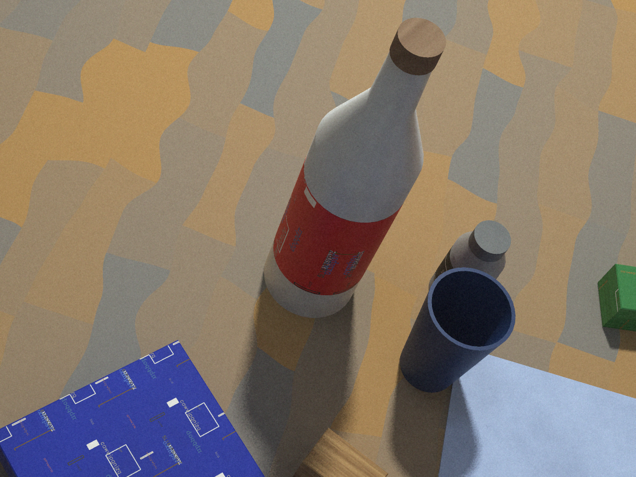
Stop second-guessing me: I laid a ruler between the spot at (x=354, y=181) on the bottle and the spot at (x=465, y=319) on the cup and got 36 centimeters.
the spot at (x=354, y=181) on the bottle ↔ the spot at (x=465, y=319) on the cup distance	36 centimeters
